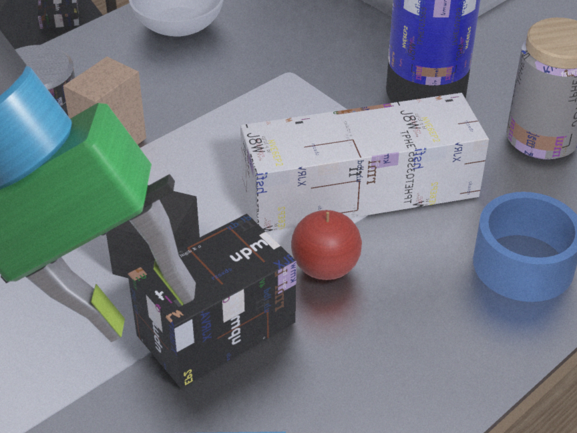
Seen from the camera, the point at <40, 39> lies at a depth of 206 cm.
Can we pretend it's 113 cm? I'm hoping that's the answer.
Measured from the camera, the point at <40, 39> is 206 cm away.
